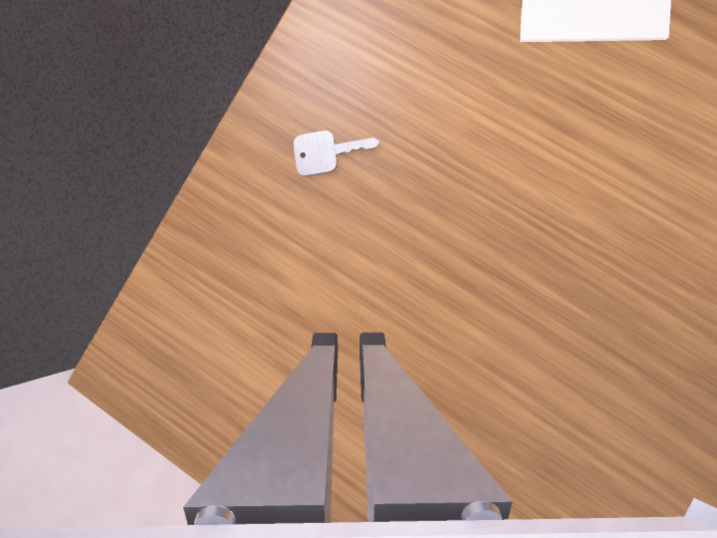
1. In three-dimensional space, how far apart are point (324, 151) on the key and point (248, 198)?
6.1 centimetres
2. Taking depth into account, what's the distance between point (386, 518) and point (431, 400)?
22 centimetres
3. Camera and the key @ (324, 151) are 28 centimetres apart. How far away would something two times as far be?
56 centimetres
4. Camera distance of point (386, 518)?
6.3 centimetres
